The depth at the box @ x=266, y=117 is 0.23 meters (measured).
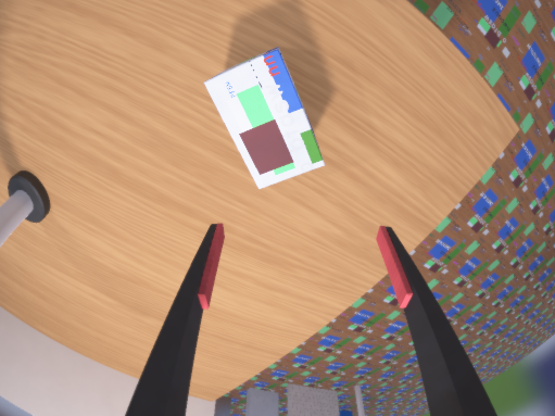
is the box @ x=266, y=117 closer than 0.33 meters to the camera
yes

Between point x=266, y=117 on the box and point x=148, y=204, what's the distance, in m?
0.256 meters

